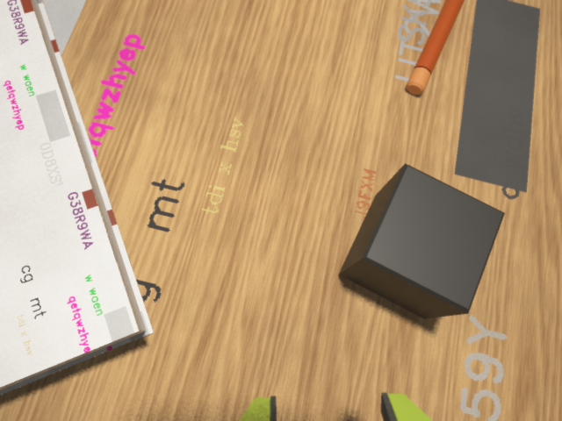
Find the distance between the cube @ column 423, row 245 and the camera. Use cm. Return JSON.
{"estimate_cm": 14}
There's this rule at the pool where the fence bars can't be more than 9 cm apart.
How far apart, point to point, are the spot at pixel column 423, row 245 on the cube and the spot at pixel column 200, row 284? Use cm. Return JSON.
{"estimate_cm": 8}
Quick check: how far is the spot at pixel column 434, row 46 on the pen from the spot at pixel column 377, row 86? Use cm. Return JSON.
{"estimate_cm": 3}
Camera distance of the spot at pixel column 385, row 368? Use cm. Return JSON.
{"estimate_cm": 16}
